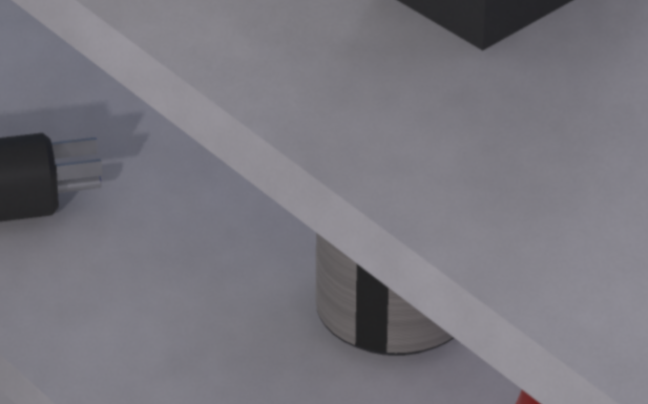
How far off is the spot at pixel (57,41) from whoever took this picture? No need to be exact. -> 101 cm
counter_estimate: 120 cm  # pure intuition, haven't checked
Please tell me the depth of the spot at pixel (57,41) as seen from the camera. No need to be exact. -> 101 cm
